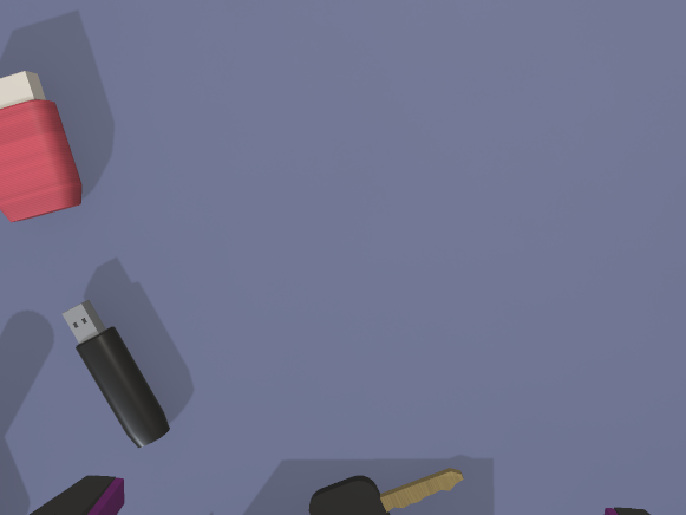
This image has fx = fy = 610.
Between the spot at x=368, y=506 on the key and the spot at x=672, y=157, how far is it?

I get 153 mm.

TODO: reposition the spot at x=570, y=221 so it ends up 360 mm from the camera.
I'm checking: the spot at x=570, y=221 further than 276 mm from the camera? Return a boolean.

false

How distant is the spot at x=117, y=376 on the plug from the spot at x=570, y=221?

It's about 158 mm.

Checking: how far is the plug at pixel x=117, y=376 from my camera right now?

206 mm, roughly.

